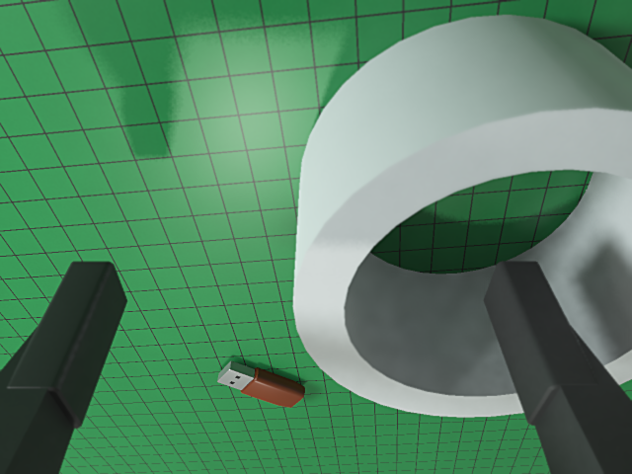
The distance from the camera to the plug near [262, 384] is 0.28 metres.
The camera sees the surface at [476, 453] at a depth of 0.359 metres.
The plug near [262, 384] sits 0.28 metres from the camera.
